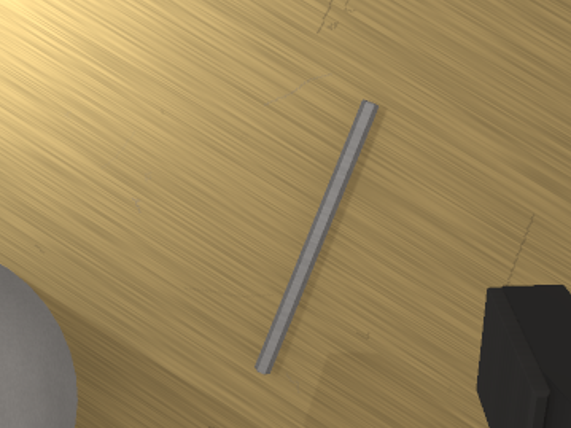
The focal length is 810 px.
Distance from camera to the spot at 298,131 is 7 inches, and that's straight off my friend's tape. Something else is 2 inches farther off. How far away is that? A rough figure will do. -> 9 inches
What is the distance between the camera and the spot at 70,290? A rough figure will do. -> 8 inches
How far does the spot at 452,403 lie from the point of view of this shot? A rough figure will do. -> 7 inches
